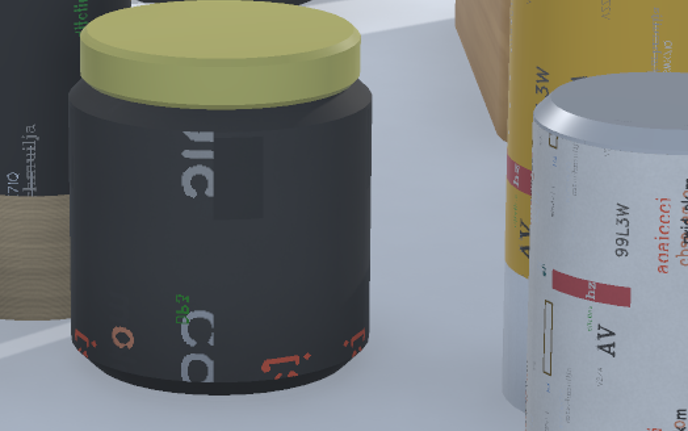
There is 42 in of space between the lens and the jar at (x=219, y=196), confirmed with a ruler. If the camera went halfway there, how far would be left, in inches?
21 in
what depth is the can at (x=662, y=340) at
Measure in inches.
34.9 in
